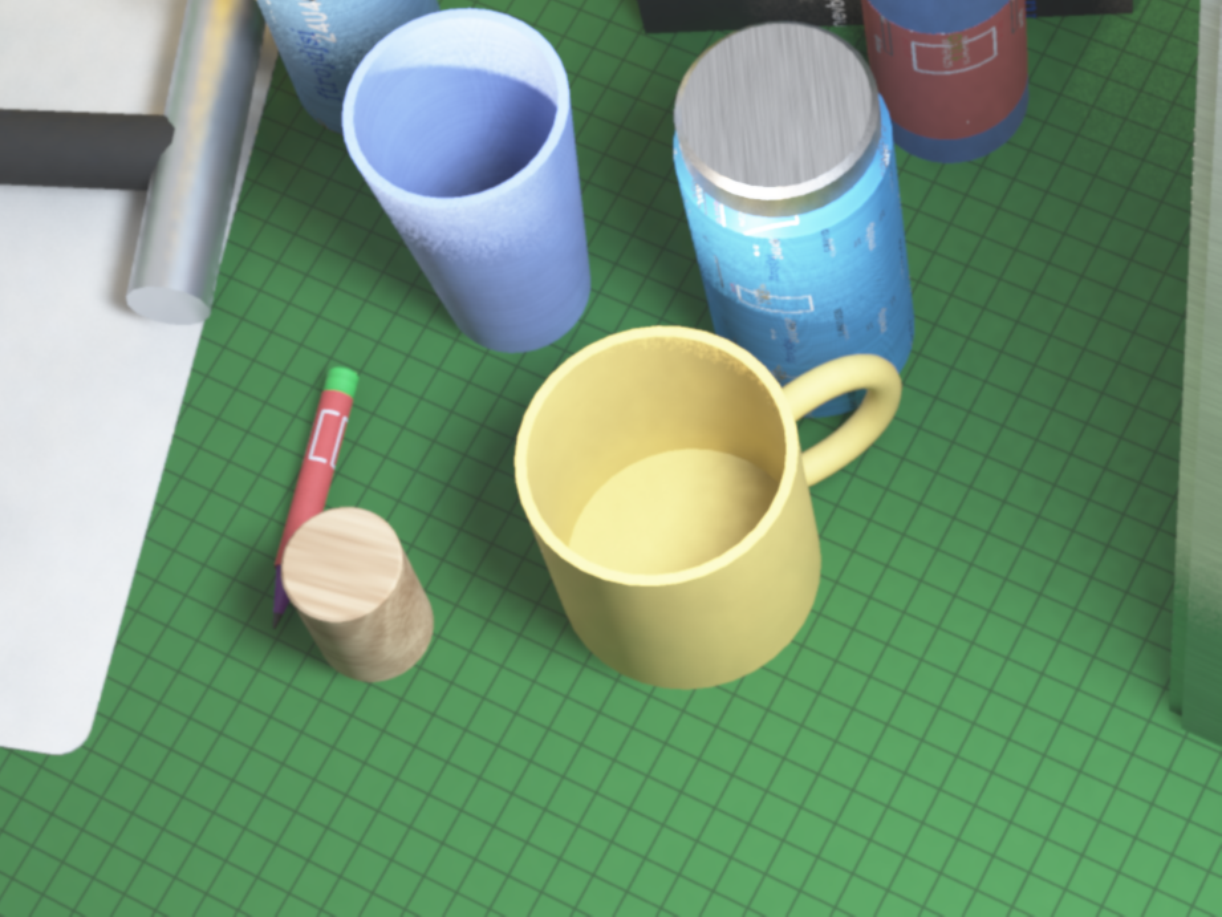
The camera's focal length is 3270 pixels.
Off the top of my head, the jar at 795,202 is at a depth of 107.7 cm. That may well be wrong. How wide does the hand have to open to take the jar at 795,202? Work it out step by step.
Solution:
Depth ≈ 90.7 cm
Endpoints: (688, 215), (898, 189)
Apparent size = √((898 − 688)² + (215 − 189)²) = 212 px
Actual size = depth × apparent size ÷ focal length = 90.7 × 212 ÷ 3270 = 5.9 cm
